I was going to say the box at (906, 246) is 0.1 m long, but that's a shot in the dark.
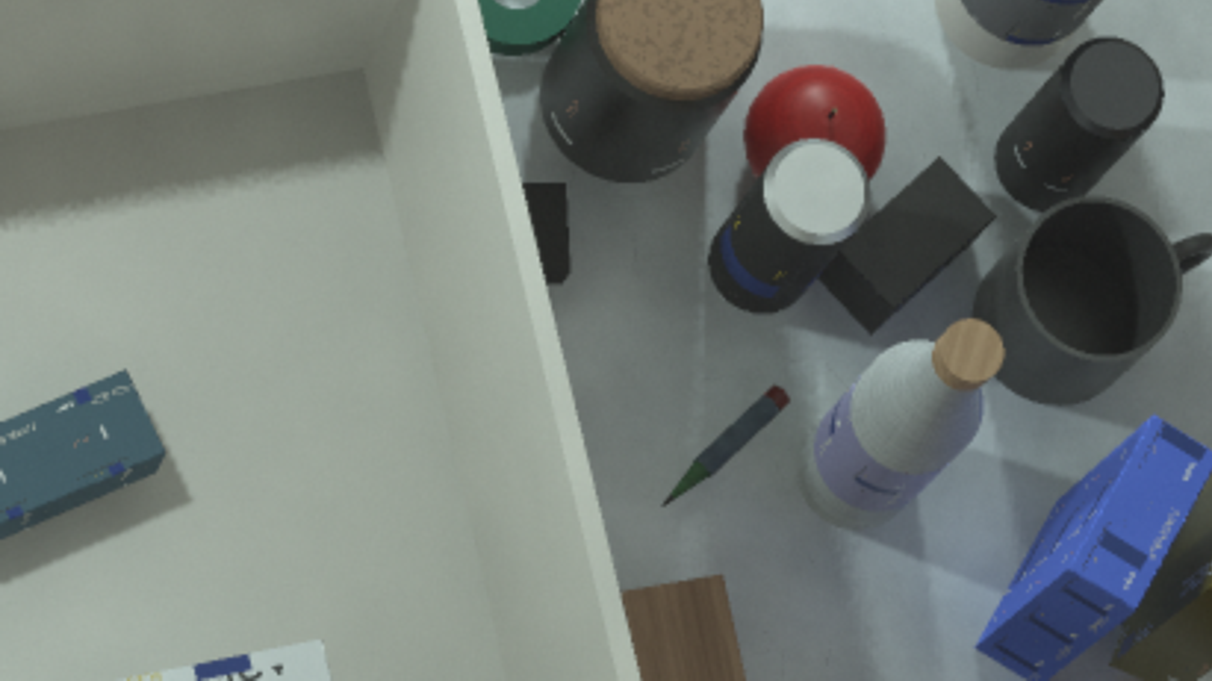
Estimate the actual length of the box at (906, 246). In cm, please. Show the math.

Distance ≈ 289.7 cm
Endpoints: (843, 301), (969, 186)
Span in the image = sqrt((969 - 843)^2 + (301 - 186)^2) = 171 px
Focal length ≈ 5810 px
True span = distance * span in the image / focal length = 289.7 * 171 / 5810 = 8.5 cm
